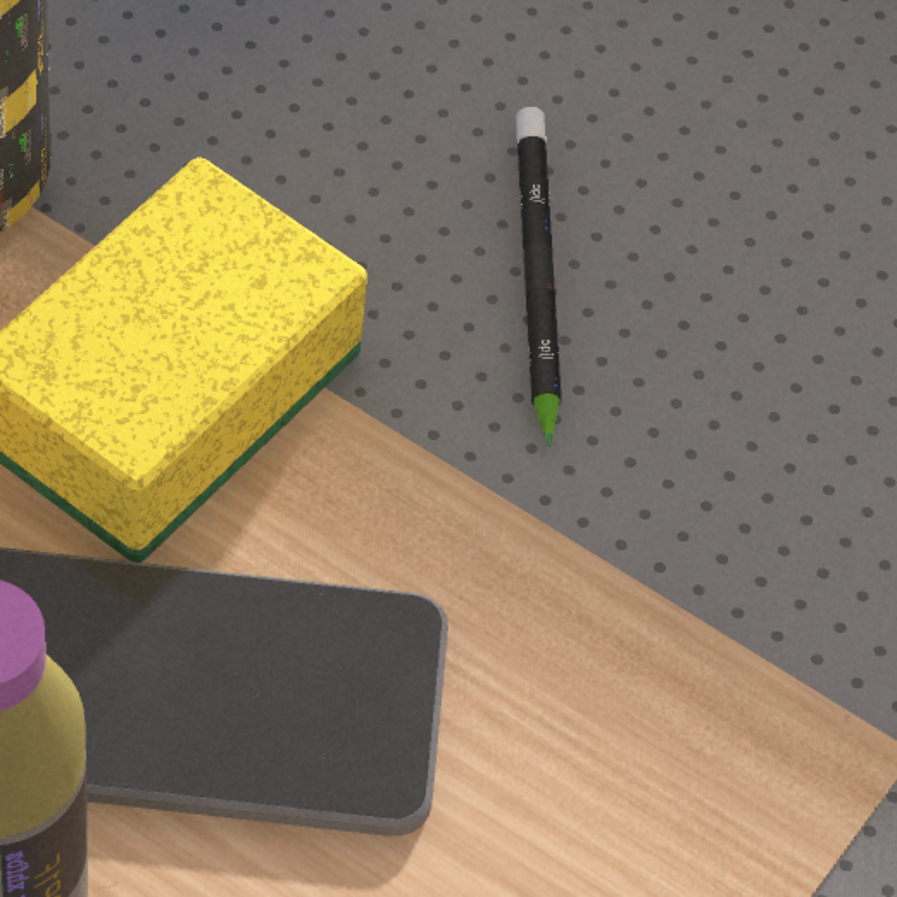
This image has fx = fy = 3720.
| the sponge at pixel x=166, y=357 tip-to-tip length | 11 centimeters. |
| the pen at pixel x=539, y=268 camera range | 113 centimeters. |
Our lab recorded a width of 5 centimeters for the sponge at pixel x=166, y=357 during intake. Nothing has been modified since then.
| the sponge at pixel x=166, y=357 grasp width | 5 centimeters. |
